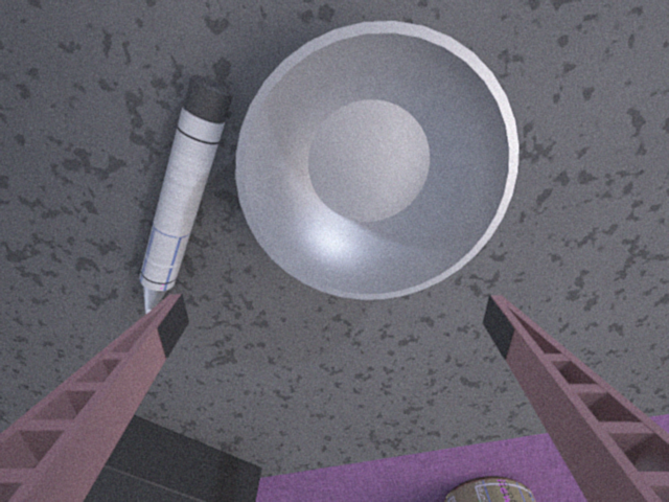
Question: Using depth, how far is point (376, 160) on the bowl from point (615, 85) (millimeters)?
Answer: 102mm.

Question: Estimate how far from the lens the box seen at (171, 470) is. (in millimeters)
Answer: 235mm.

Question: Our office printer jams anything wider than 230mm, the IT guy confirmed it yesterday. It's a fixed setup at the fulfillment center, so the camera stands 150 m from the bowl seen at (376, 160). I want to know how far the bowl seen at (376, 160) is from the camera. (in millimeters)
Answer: That 150 m doesn't fit this picture. I'd estimate 154mm.

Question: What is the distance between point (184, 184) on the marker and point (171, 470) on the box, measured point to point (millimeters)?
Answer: 206mm.

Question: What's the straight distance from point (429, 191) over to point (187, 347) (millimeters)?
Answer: 172mm.

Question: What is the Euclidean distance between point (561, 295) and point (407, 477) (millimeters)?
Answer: 197mm.

